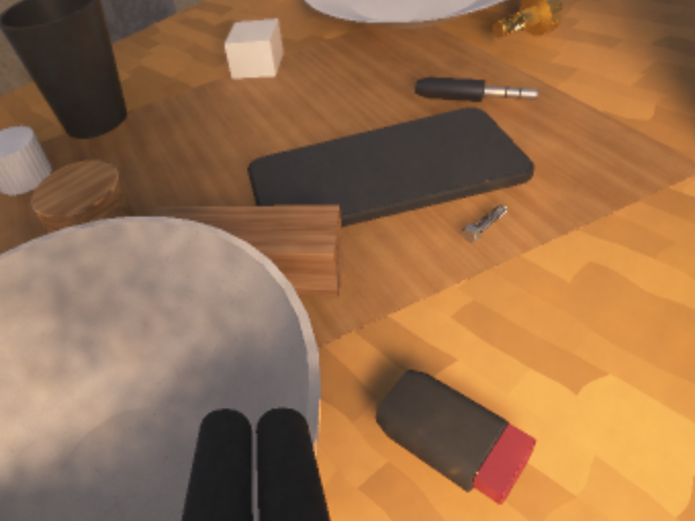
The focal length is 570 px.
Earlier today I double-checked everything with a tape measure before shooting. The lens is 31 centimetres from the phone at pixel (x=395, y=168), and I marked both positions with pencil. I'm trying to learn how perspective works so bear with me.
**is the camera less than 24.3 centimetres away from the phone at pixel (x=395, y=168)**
no

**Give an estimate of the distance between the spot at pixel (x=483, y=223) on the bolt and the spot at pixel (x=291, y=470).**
19.9 centimetres

